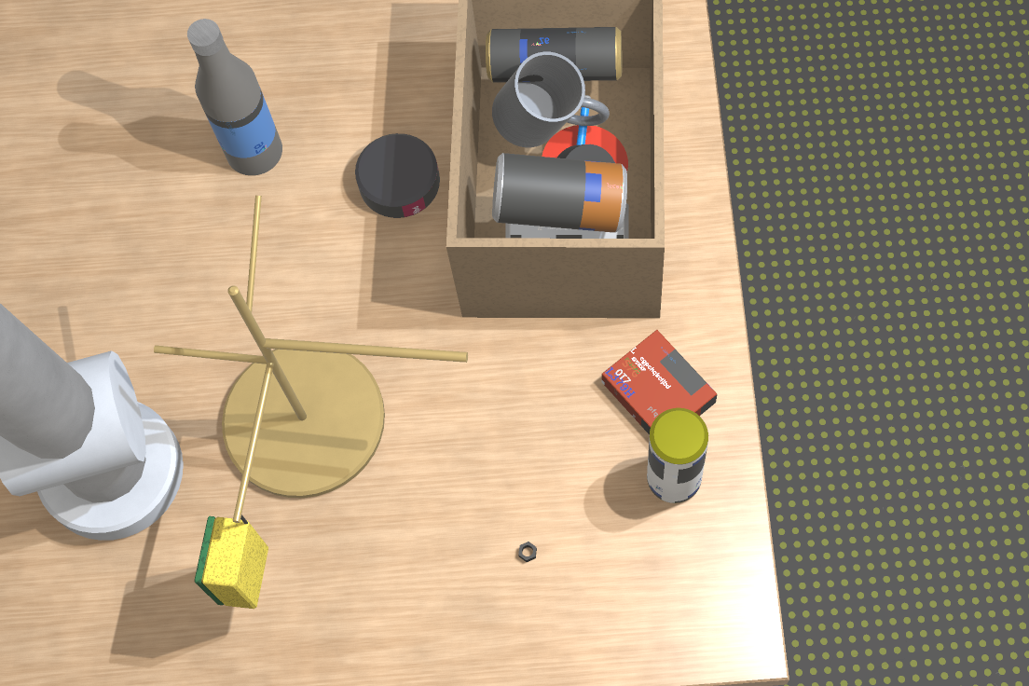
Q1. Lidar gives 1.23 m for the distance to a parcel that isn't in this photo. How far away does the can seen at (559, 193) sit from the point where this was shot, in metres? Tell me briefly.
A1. The z-distance from the camera to the can seen at (559, 193) is 1.5 m.

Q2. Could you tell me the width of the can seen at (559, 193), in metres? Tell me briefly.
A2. The can seen at (559, 193) has a width of 0.06 m.

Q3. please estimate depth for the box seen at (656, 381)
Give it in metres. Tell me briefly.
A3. Measured from the camera, the box seen at (656, 381) is 1.58 m away.

